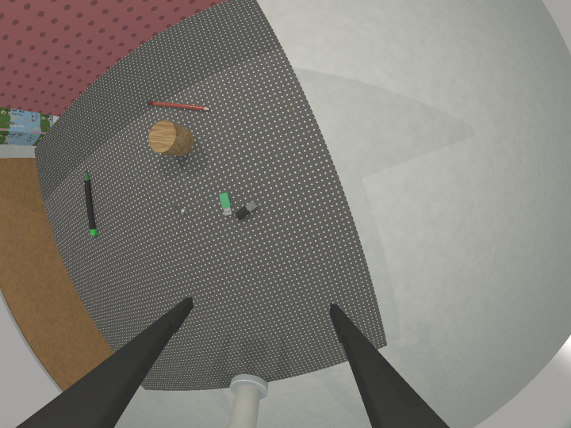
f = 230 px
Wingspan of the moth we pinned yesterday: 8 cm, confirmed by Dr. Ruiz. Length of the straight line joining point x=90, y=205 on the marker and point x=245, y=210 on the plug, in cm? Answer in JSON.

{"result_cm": 35}

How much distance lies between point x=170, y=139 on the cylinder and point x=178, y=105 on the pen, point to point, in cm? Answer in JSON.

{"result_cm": 9.2}

